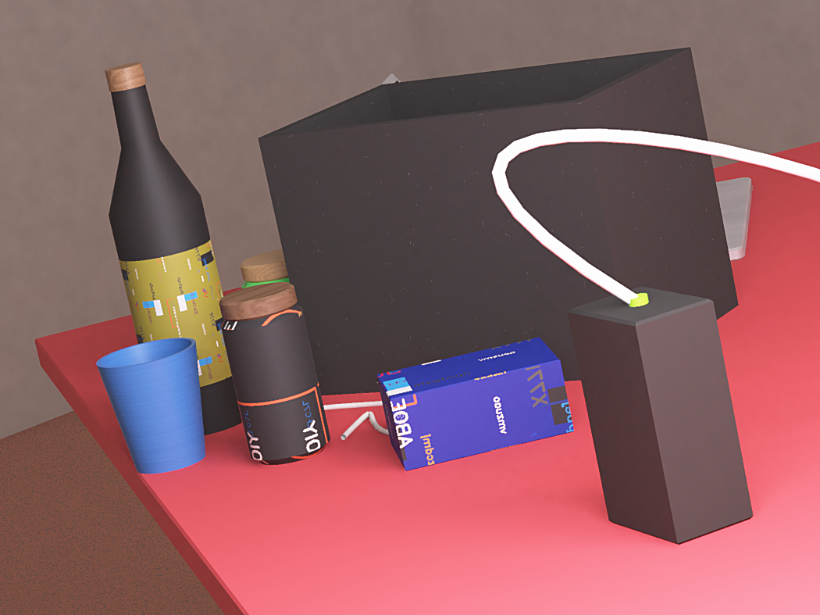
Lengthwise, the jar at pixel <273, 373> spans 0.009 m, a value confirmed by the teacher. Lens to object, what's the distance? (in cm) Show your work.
0.009 m can't be right, so I'll go by the picture.
Actual size ≈ 13.6 cm
Edges: (254, 286), (293, 461)
Size in the image = sqrt((293 - 254)^2 + (461 - 286)^2) = 179 px
Focal length ≈ 2970 px
Depth = focal length * actual size / size in the image = 2970 * 13.6 / 179 = 225.7 cm
